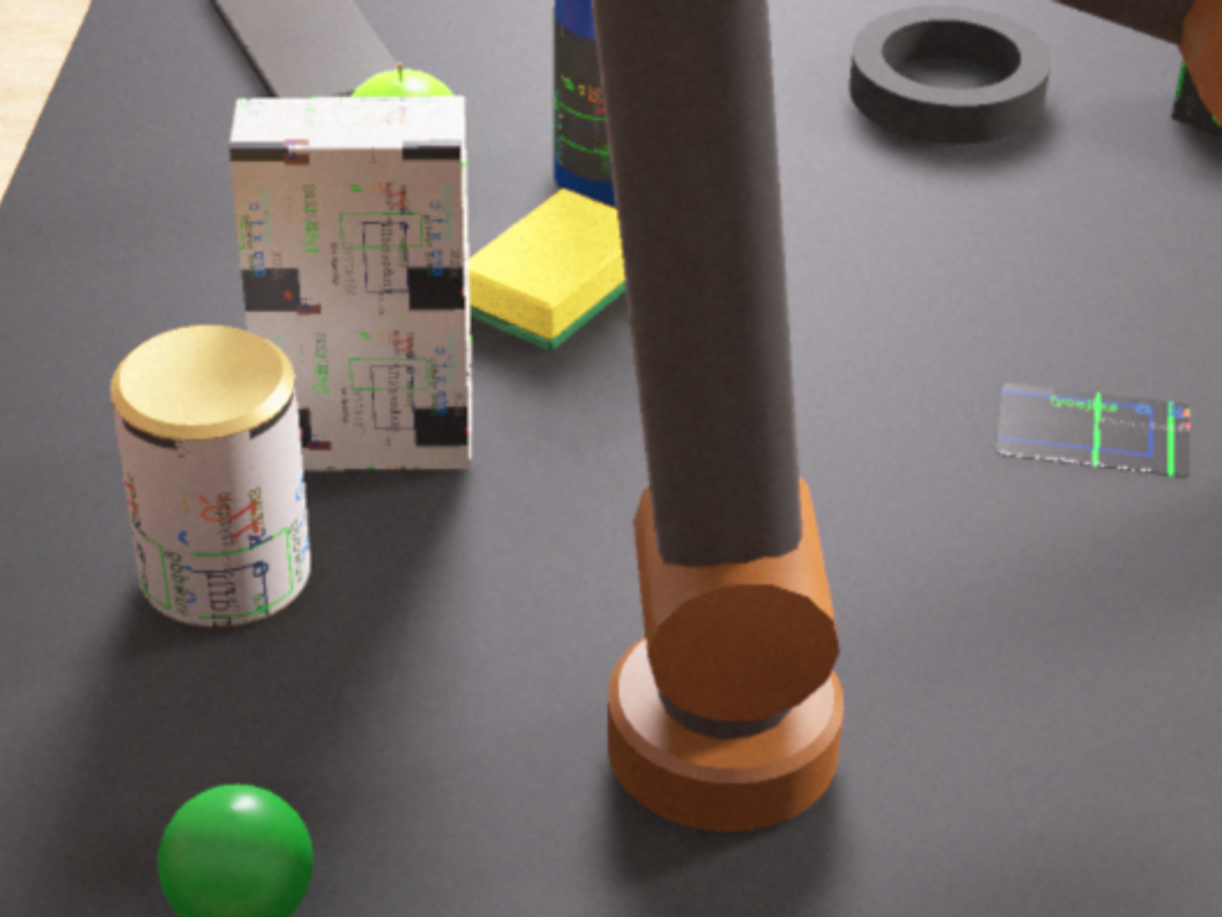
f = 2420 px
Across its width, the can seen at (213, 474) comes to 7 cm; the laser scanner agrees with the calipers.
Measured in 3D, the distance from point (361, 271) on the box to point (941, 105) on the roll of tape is 40 cm.
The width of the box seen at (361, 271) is 9 cm.
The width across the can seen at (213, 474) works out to 7 cm.
